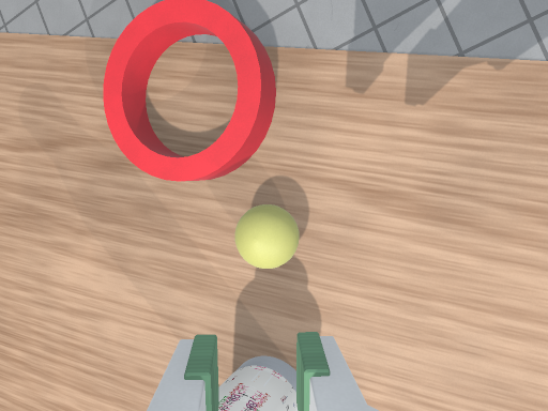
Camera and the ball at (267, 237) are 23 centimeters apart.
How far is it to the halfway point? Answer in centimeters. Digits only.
11.5
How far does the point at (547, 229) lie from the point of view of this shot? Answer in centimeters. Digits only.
21.8
